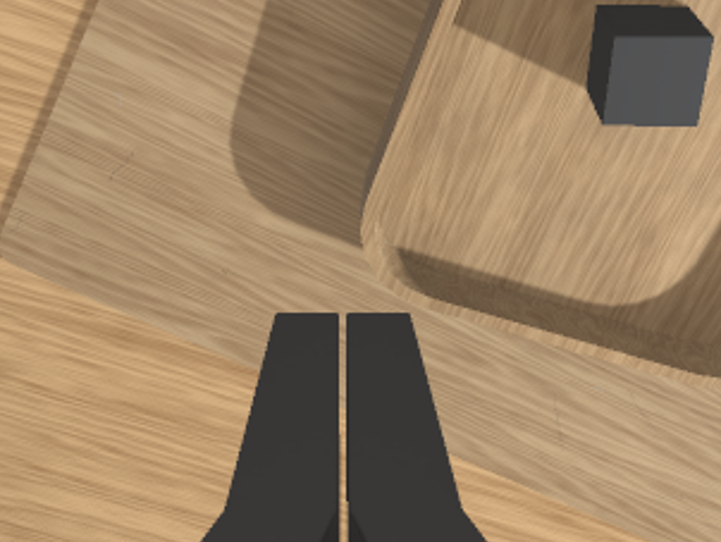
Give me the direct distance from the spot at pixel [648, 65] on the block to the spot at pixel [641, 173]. 7.2 cm.
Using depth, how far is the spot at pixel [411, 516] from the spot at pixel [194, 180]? 36.4 cm.
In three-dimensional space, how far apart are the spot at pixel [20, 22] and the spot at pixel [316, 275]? 16.5 cm.
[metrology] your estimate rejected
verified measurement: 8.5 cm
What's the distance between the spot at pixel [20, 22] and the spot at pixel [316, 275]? 8.5 cm.
